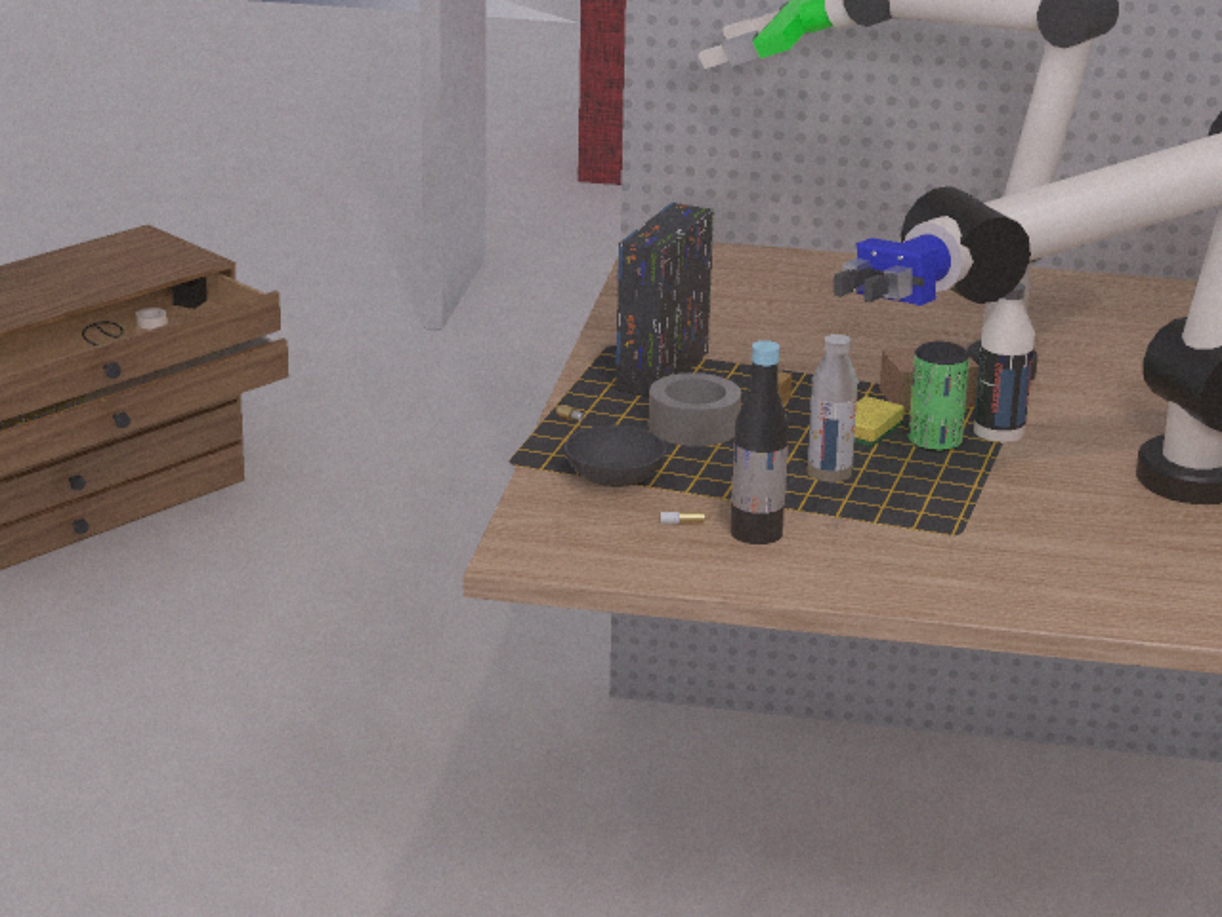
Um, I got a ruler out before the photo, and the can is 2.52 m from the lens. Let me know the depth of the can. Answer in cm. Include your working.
Depth ≈ 252.0 cm (as stated)
Answer: 252.0 cm
